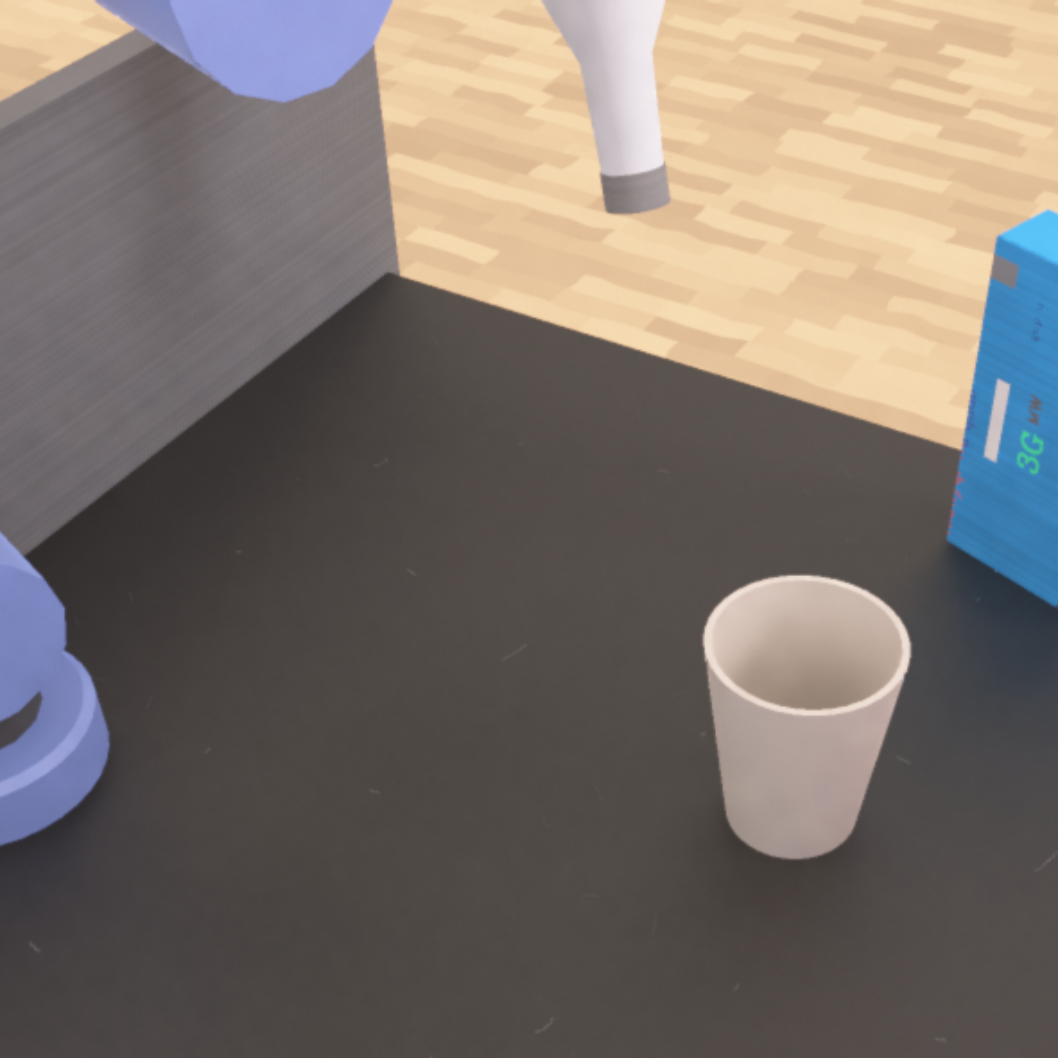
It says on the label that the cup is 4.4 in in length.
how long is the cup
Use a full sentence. The true length of the cup, not its pixel size, is 4.4 in.
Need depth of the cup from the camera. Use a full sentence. The distance from the camera to the cup is 27.5 in.
